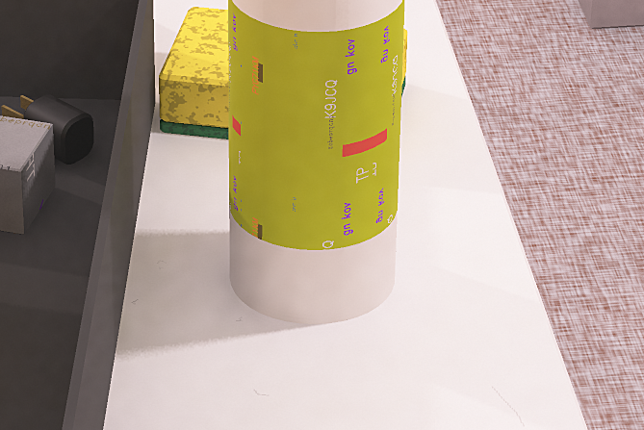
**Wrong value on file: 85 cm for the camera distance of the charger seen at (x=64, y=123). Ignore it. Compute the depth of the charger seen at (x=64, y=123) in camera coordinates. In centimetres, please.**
136

